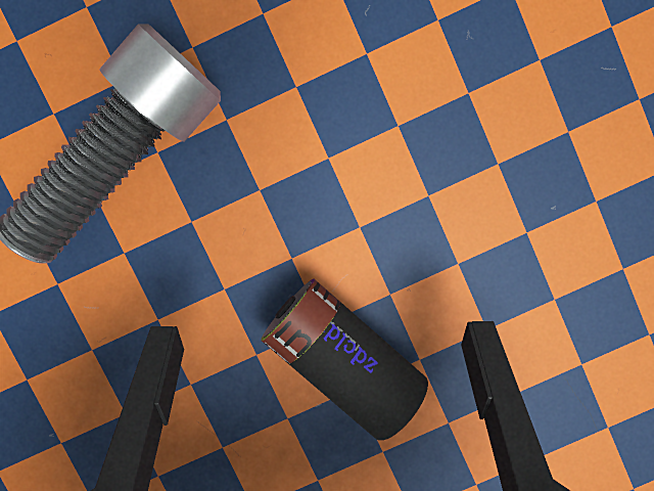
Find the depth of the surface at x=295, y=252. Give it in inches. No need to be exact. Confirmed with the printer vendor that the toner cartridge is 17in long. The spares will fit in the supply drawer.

7in

